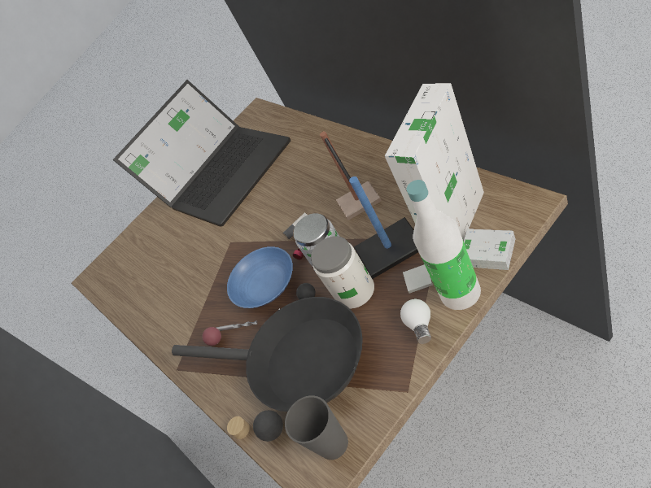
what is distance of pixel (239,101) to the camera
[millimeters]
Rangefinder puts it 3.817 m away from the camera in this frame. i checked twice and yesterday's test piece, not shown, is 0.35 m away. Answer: 3817 mm.
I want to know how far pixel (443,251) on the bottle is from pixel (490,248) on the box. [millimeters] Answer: About 228 mm.
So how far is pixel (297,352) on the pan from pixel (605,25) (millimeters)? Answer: About 2449 mm.
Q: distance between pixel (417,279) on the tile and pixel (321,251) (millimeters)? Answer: About 235 mm.
